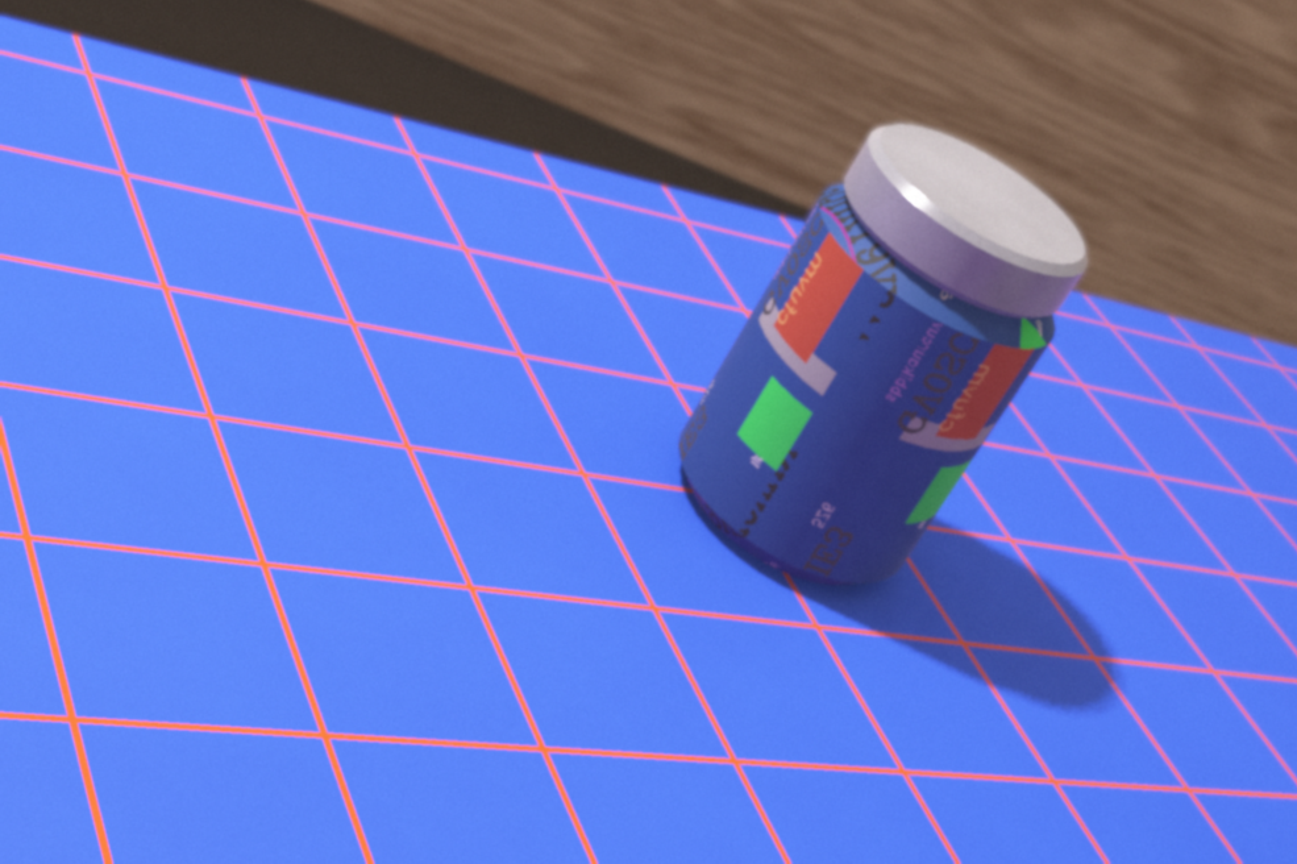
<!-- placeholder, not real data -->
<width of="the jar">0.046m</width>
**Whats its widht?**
Edge to edge, the jar spans 0.06m.

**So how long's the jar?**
The longest visible dimension of the jar is 0.106m.

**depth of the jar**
The jar is at a depth of 0.478m.

